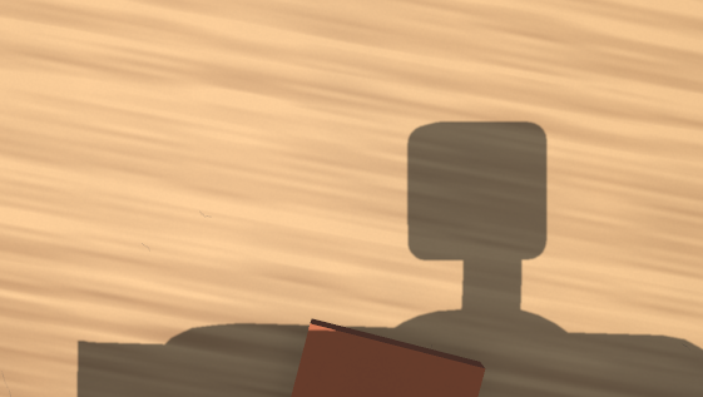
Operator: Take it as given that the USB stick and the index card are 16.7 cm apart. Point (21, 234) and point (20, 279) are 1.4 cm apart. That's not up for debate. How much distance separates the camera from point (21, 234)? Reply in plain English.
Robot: 19.3 cm.
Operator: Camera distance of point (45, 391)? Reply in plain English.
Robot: It's 19.4 cm away.
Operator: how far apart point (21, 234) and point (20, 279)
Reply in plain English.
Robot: The stated value is 1.4 cm.
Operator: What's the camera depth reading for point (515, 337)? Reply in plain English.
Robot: The depth is 19.4 cm.
